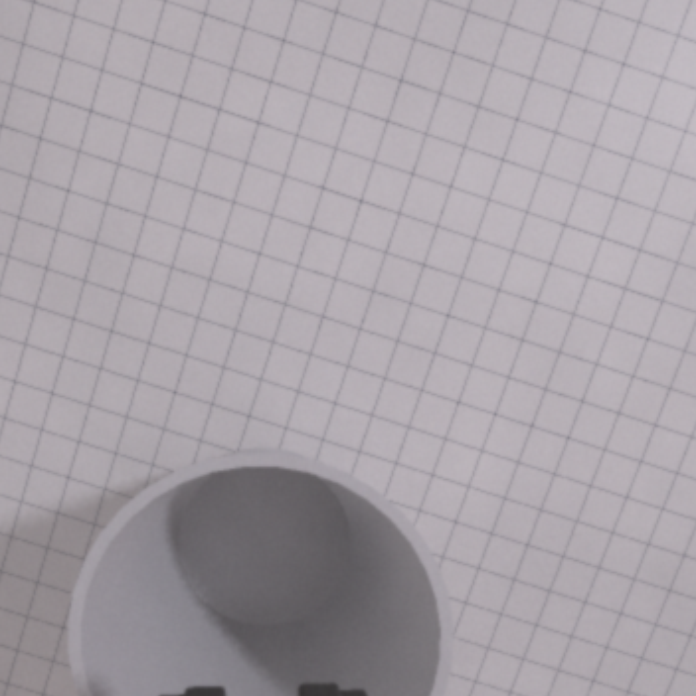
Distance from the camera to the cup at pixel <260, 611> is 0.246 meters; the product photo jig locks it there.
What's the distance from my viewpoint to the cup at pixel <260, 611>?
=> 0.246 meters
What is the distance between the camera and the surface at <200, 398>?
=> 0.244 meters
